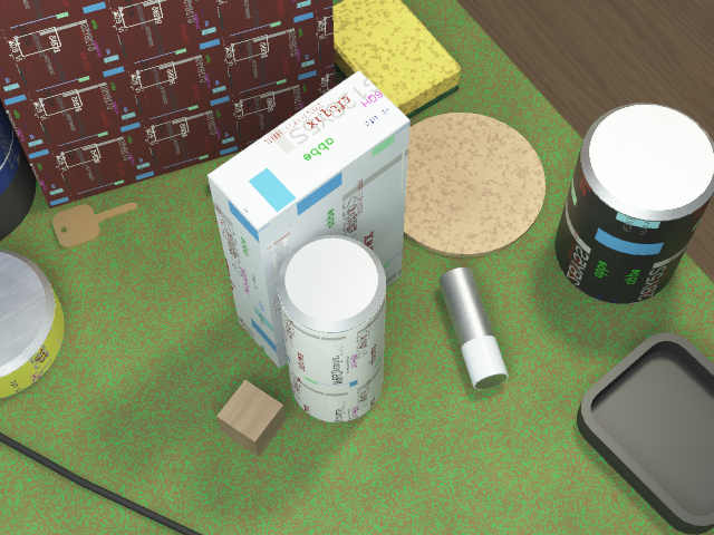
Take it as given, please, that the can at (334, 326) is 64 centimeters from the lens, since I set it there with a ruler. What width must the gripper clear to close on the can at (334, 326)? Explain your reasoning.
Depth = 64.0 cm (as stated)
Edge pixels: (283, 328), (384, 328)
Span in pixels = 384 - 283 = 101 px
Focal length ~ 1250 px
Real span = depth * span in pixels / focal length = 64.0 * 101 / 1250 = 5.2 cm
